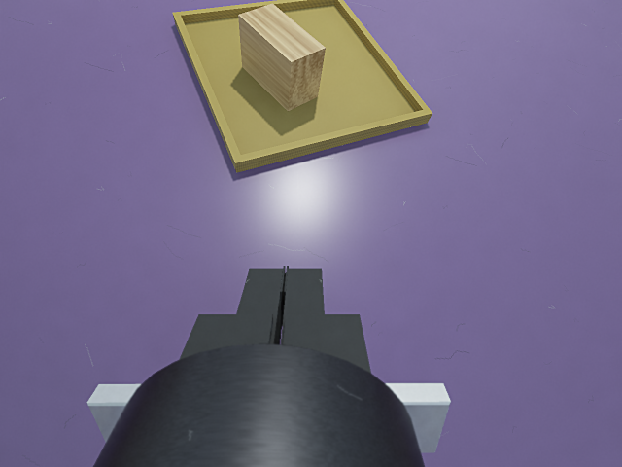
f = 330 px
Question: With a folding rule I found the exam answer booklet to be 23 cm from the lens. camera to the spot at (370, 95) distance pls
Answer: 29.6 cm

